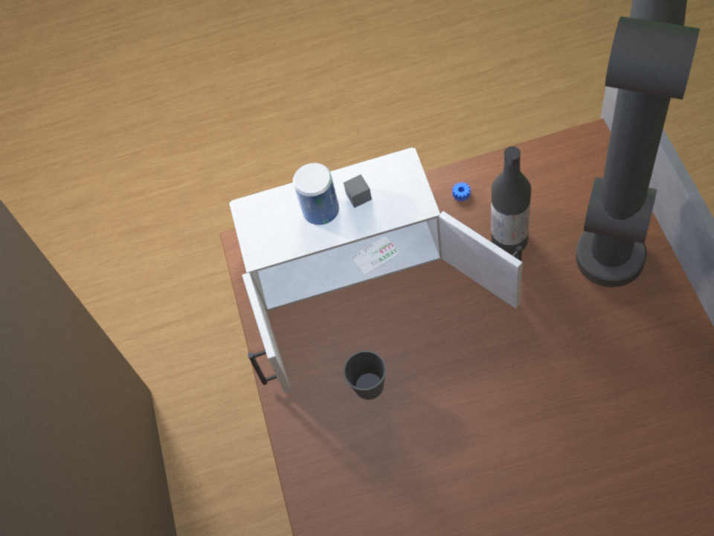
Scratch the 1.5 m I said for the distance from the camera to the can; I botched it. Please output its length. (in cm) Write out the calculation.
Distance ≈ 184.7 cm
Edges: (308, 164), (325, 223)
Apparent span = √((325 - 308)² + (223 - 164)²) = 61 px
Focal length ≈ 970 px
Actual span = distance × apparent span / focal length = 184.7 × 61 / 970 = 11.6 cm
